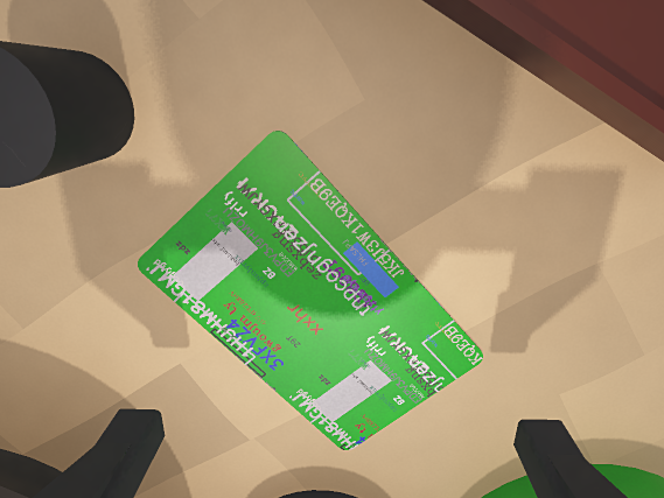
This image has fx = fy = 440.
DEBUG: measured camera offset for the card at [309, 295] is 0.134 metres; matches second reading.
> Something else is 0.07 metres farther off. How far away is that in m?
It works out to 0.204 metres.
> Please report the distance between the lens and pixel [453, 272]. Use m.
Depth: 0.131 metres.
